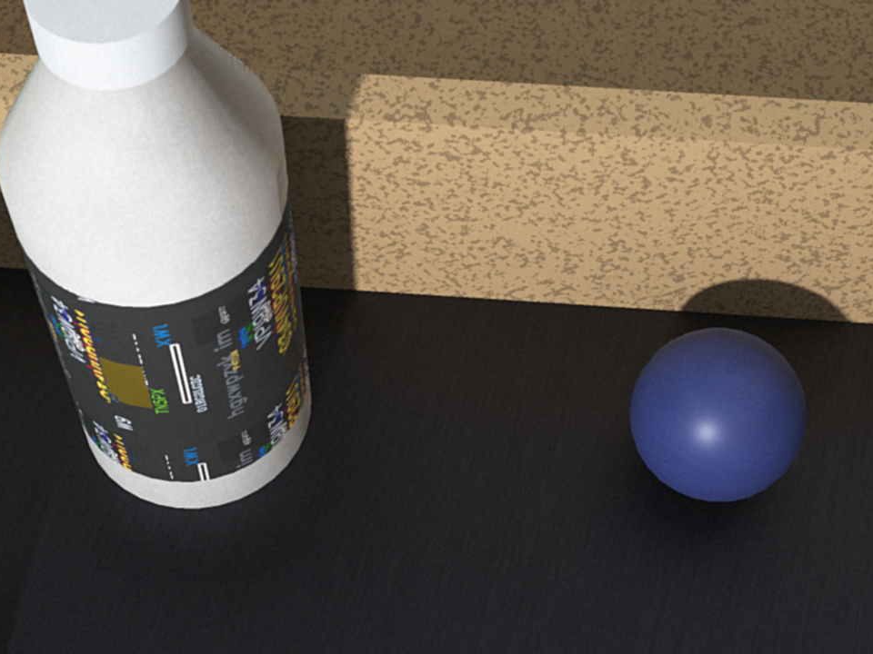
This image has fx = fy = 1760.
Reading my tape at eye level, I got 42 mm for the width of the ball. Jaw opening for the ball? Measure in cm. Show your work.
Actual size ≈ 4.2 cm (from the question)
No estimate is needed, so the answer is 4.2 cm.
